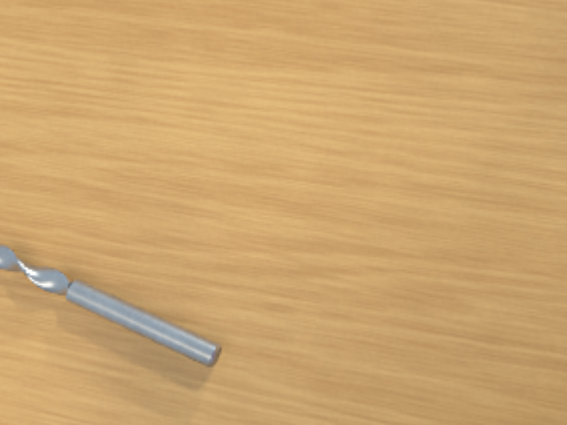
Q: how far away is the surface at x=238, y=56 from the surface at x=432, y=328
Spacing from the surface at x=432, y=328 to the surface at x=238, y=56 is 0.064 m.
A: 0.064 m
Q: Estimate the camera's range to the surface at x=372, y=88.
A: 0.163 m
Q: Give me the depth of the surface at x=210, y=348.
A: 0.158 m
